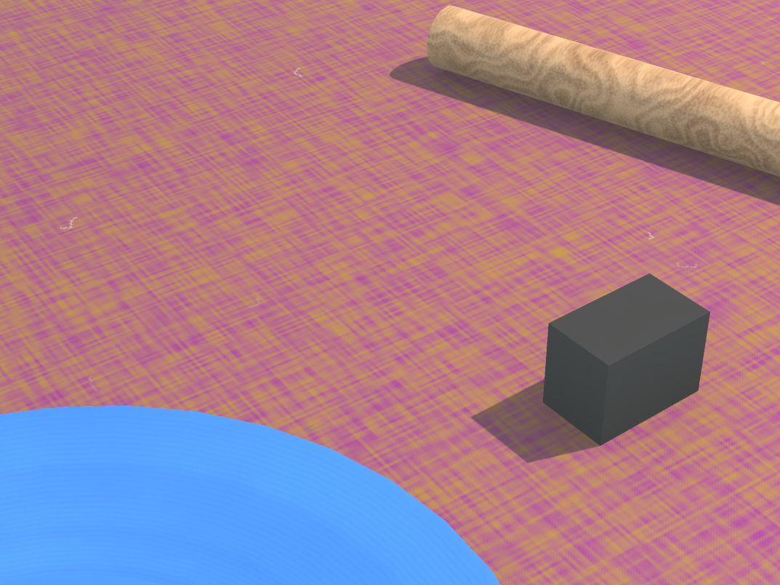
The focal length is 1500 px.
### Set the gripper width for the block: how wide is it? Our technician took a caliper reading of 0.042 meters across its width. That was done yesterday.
0.042 meters

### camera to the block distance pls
0.453 meters

